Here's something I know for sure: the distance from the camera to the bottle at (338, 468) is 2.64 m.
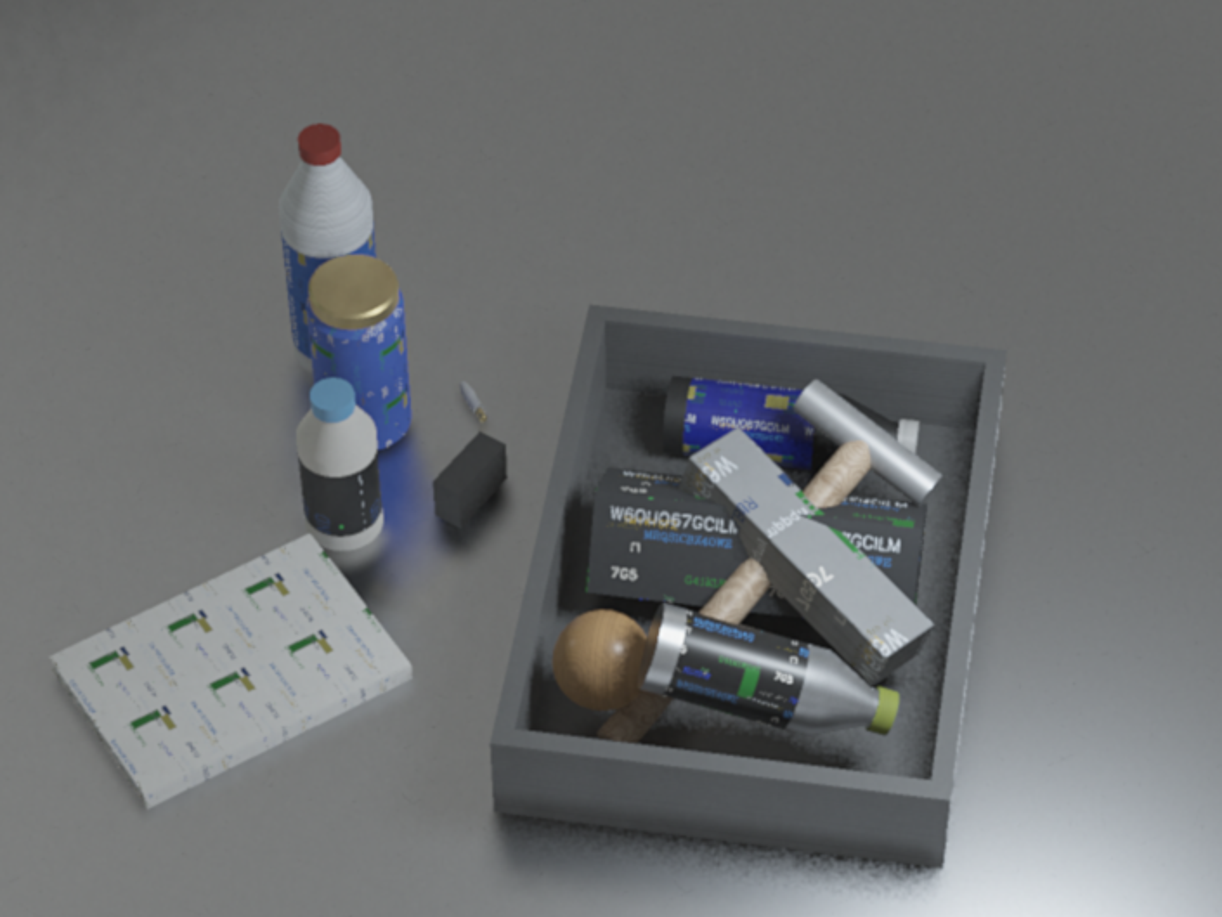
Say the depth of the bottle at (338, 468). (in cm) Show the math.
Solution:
Distance = 264.0 cm (your figure)
Answer: 264.0 cm
